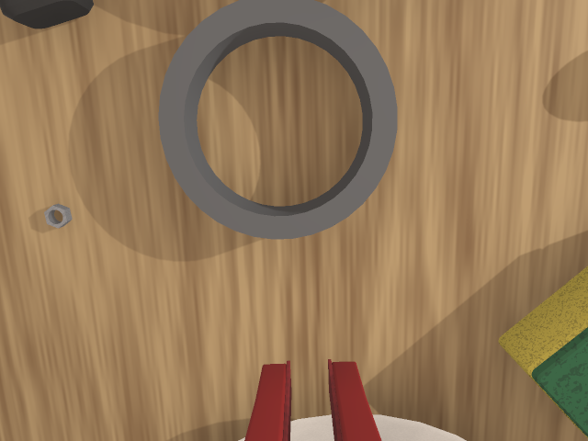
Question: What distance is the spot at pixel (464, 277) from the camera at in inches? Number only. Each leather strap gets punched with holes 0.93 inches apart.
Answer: 8.3

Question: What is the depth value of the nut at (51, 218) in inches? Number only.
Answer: 7.9

